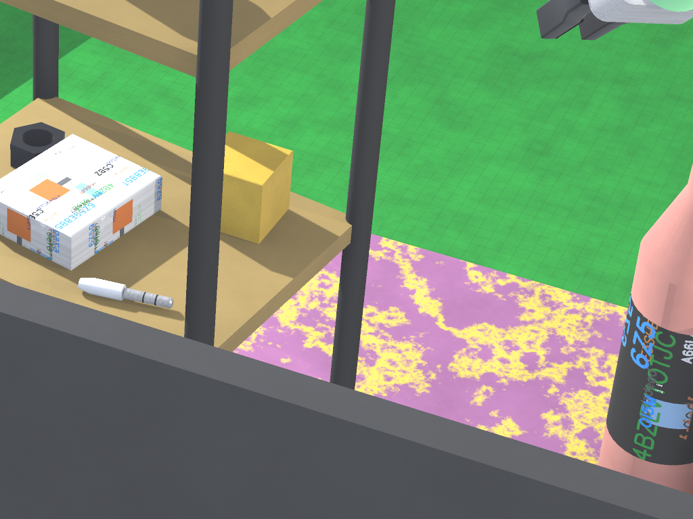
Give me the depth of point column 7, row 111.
Its depth is about 336.5 cm.
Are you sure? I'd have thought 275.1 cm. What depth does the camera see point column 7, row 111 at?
About 336.5 cm from the camera.
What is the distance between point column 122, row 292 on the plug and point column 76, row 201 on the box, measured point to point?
I get 7.3 cm.
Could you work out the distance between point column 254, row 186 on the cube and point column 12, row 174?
14.9 cm
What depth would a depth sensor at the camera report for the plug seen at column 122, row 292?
Close to 129.9 cm.
